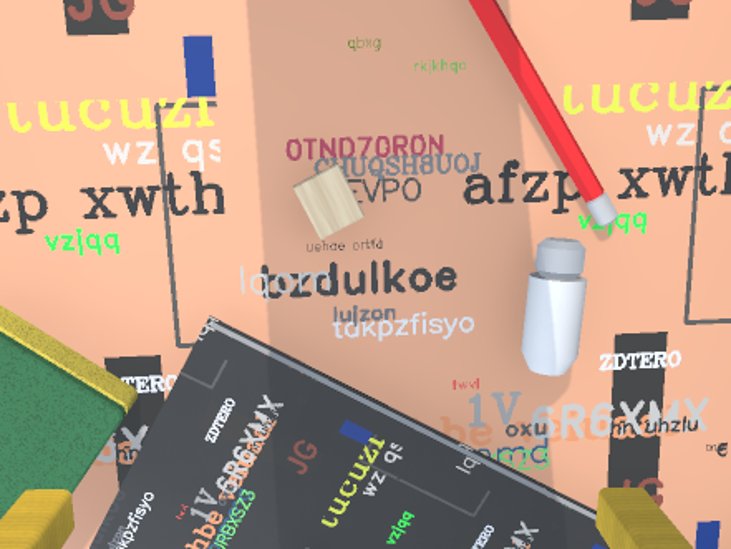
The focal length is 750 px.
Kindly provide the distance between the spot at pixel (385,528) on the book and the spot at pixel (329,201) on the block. 130 mm
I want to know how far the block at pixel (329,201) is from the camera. 273 mm
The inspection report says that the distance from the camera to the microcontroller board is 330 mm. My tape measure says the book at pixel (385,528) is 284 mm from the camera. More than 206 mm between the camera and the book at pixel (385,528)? yes
